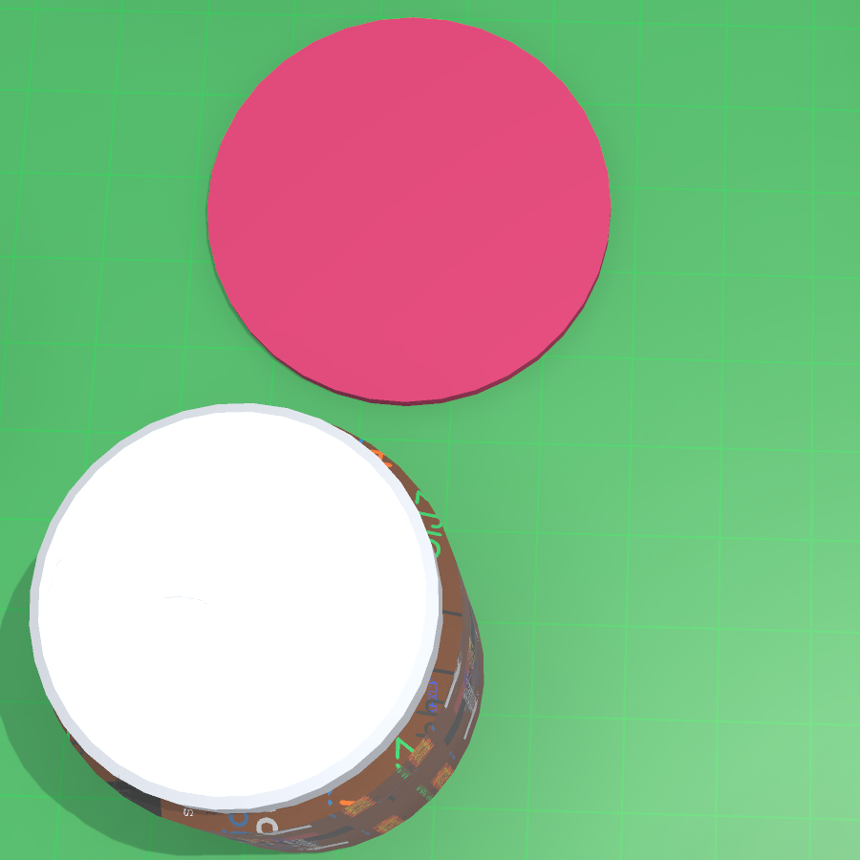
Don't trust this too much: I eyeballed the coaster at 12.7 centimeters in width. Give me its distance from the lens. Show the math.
True size: about 9.0 cm
Edge pixels: (227, 292), (593, 130)
Size in the image = sqrt((593 - 227)^2 + (292 - 130)^2) = 400 px
Focal length: about 2230 px
Depth = focal length * true size / size in the image = 2230 * 9.0 / 400 = 50.2 cm
